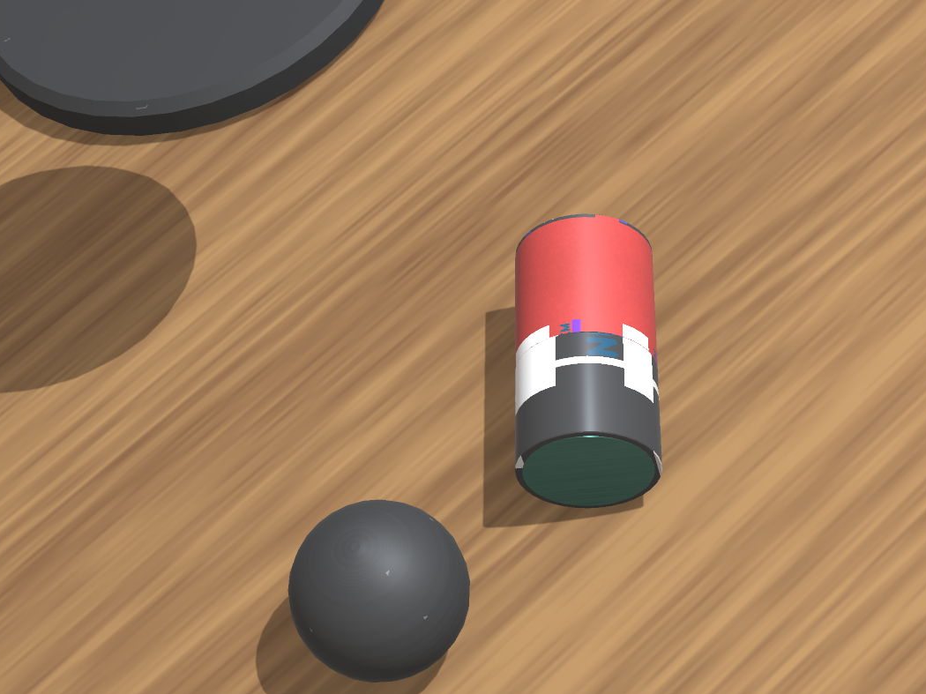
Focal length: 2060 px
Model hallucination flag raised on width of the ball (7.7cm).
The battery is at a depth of 45.8cm.
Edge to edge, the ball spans 3.9cm.
